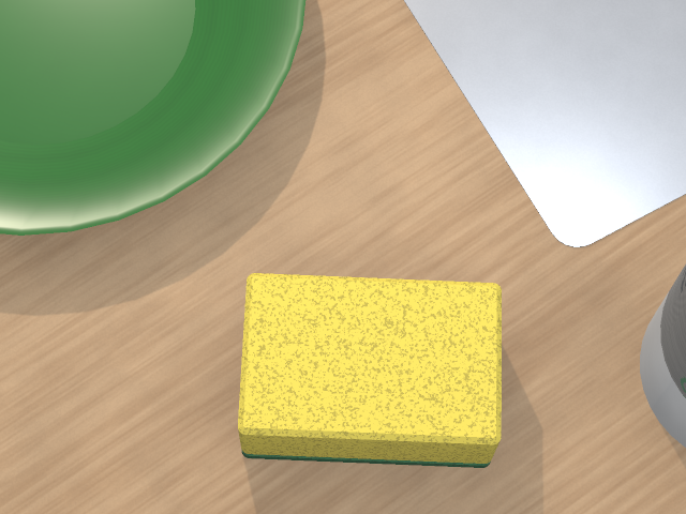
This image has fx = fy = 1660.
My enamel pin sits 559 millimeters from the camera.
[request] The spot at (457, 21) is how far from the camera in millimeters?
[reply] 677mm
